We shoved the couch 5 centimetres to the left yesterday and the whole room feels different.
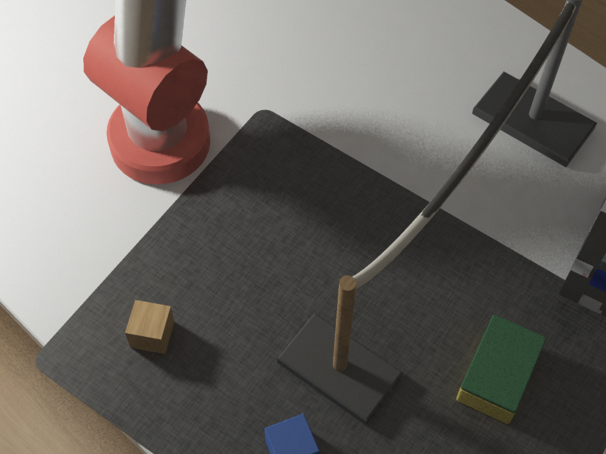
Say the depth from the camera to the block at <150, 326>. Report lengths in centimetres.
101 centimetres
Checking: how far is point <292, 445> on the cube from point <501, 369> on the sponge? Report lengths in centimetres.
22 centimetres
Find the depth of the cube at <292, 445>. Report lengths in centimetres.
94 centimetres
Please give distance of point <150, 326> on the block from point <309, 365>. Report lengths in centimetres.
16 centimetres
